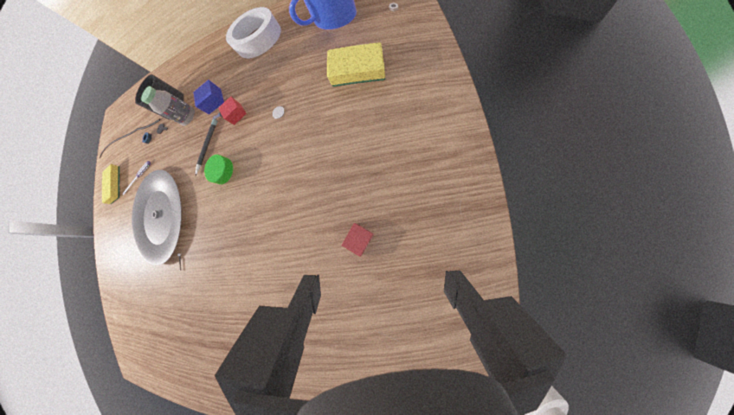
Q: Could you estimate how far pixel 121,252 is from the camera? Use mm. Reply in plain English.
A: It's about 443 mm away.
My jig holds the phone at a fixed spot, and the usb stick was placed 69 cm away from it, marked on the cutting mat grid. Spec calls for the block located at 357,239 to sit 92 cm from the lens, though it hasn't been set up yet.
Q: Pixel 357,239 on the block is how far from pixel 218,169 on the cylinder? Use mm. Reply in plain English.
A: About 259 mm, straight-line.
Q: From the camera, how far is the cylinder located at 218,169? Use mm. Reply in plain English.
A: Estimated at 378 mm.
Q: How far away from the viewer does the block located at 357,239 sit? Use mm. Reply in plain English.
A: I'd say 343 mm.
